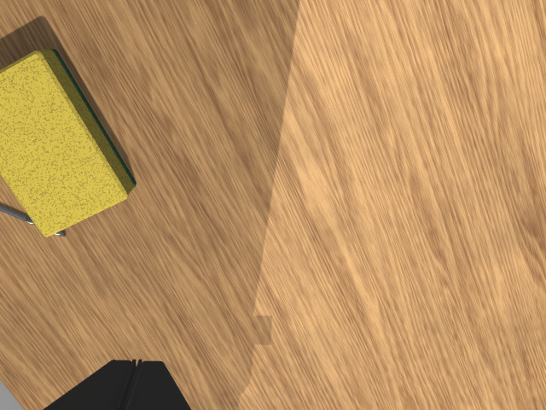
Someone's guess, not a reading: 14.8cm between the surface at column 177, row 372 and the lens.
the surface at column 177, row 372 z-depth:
40.7cm
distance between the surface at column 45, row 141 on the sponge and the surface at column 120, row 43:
8.2cm
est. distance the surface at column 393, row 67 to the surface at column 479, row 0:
6.7cm
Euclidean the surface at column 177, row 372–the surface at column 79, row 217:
17.1cm
